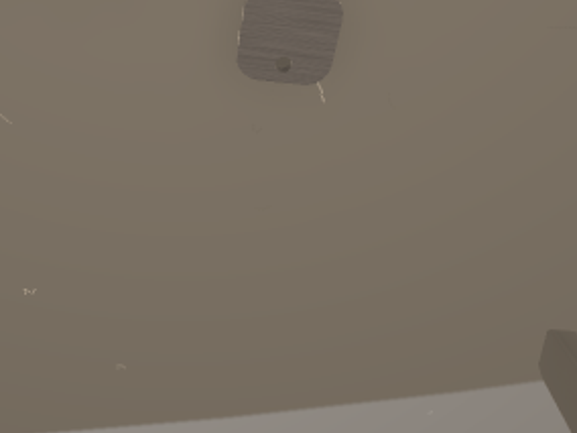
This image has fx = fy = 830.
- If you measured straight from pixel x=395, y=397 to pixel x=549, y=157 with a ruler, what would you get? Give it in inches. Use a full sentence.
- The vector from pixel x=395, y=397 to pixel x=549, y=157 has a length of 3.6 in.
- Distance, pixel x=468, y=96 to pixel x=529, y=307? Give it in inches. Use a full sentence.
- A straight line from pixel x=468, y=96 to pixel x=529, y=307 would be 2.9 in long.
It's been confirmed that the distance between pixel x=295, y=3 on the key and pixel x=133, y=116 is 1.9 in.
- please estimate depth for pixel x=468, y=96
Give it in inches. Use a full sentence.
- Relative to the camera, pixel x=468, y=96 sits at a depth of 8.3 in.
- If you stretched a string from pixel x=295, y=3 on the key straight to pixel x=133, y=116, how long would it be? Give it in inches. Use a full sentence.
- Going straight from pixel x=295, y=3 on the key to pixel x=133, y=116 covers 1.9 in.
